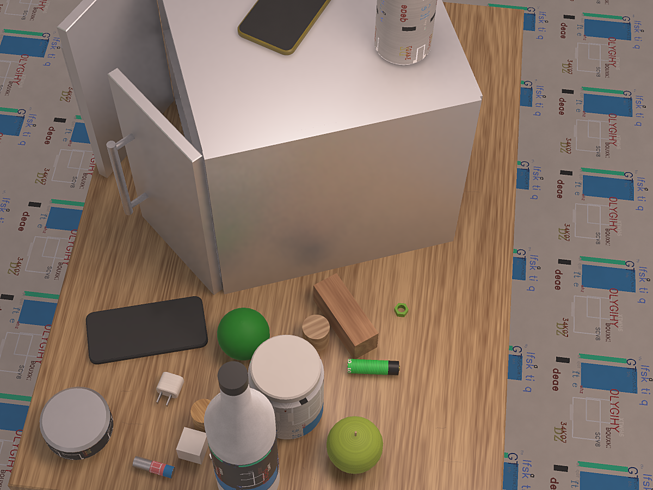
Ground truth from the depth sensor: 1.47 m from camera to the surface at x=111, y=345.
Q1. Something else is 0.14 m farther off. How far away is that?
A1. 1.61 m

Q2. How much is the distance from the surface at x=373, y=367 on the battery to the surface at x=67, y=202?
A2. approx. 1.31 m

